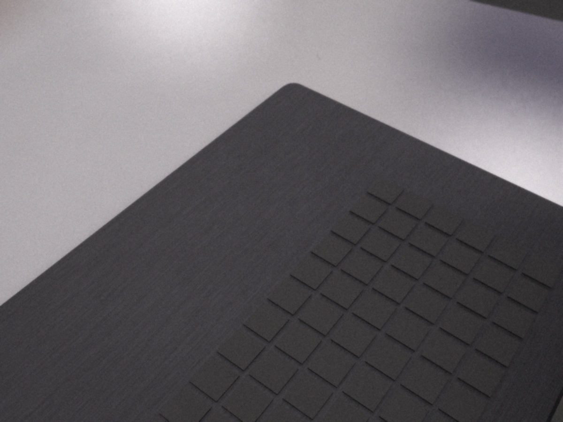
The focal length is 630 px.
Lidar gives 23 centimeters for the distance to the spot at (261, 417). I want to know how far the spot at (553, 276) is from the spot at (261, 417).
approx. 14.2 centimeters
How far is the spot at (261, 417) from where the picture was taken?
23 centimeters
